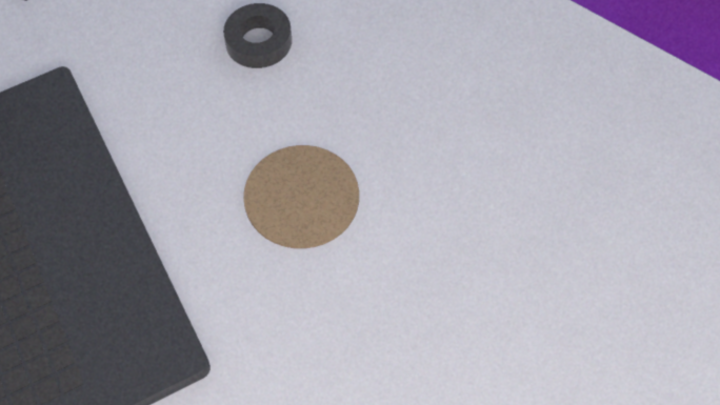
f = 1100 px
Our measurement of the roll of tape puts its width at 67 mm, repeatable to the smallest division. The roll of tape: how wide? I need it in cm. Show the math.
Real span = 6.7 cm (from the question)
Answer: 6.7 cm
